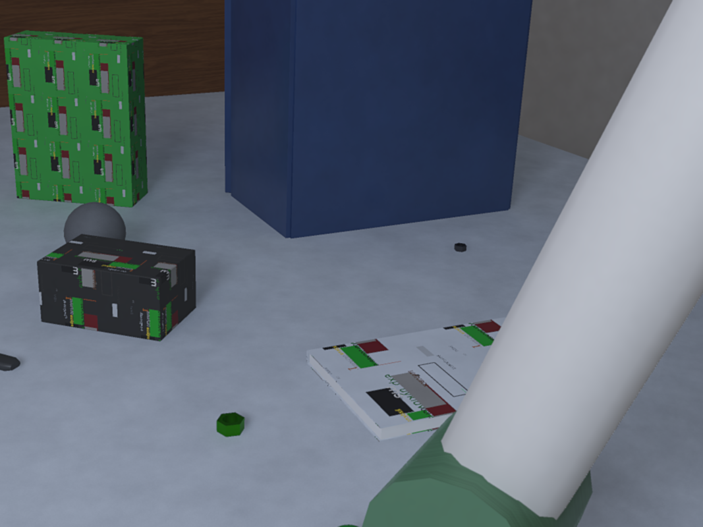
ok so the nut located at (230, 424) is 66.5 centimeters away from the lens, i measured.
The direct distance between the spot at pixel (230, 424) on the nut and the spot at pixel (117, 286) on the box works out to 18.6 centimeters.
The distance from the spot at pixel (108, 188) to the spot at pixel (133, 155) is 4.7 centimeters.
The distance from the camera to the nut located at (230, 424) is 66.5 centimeters.
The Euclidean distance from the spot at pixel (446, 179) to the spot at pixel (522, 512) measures 75.8 centimeters.
